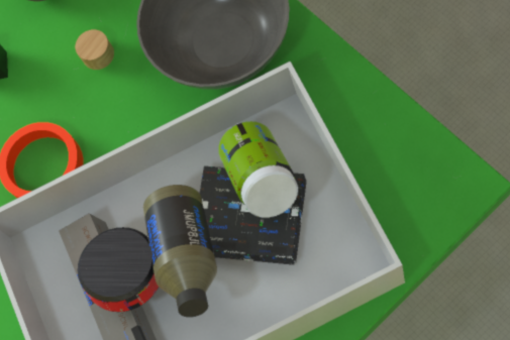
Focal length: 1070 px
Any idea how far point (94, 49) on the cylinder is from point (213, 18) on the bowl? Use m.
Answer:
approx 0.15 m
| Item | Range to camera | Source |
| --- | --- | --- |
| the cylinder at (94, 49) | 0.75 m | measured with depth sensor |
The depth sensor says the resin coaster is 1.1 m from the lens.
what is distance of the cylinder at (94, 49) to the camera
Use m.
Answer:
It's 0.75 m away.
